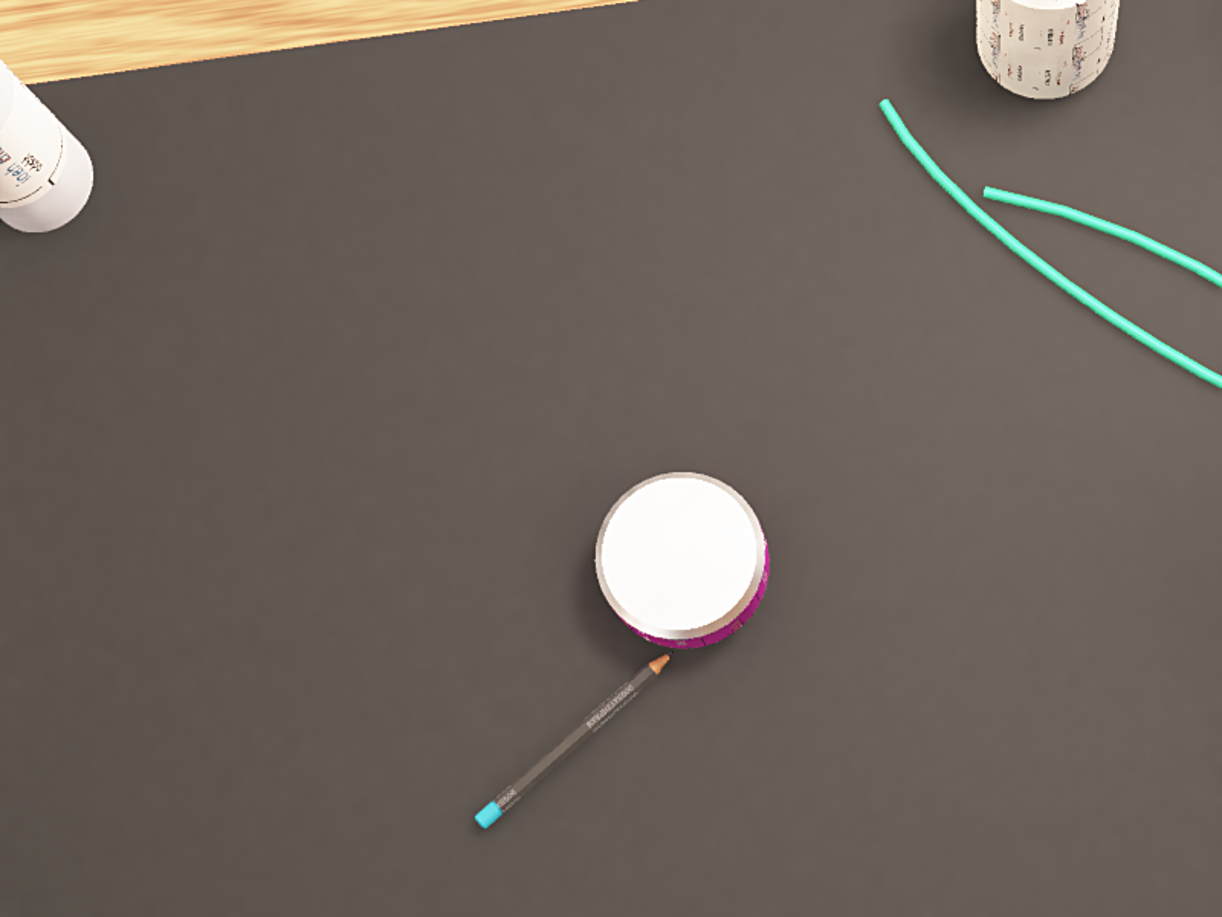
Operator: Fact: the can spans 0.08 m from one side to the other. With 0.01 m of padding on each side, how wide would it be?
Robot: 0.1 m
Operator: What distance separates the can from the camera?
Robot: 1.16 m
